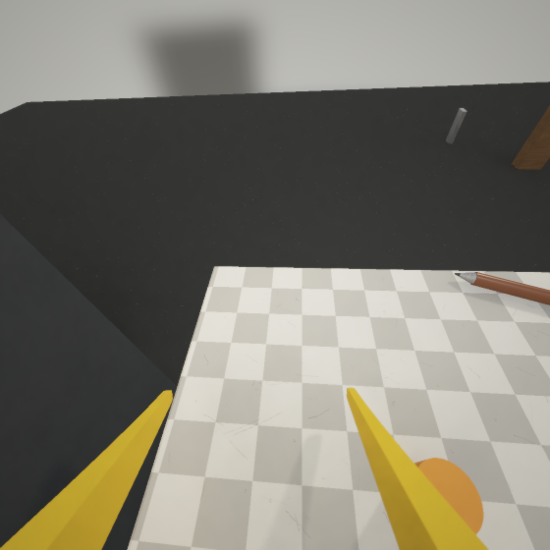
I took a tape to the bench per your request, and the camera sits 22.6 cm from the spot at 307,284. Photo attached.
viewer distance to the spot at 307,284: 22.6 cm
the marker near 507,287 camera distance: 20.2 cm
